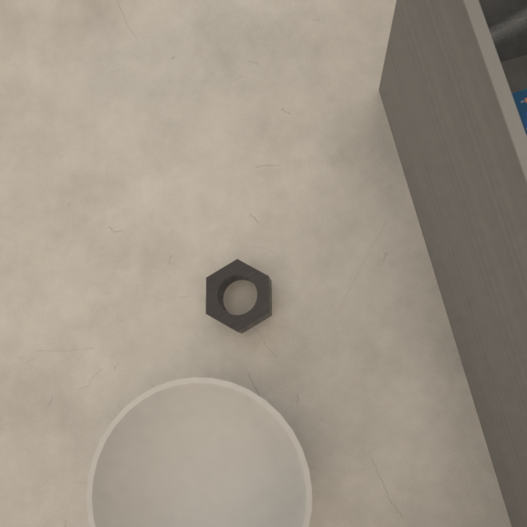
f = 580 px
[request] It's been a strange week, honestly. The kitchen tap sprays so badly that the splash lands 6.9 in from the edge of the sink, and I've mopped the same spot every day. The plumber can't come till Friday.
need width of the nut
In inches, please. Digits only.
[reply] 1.8
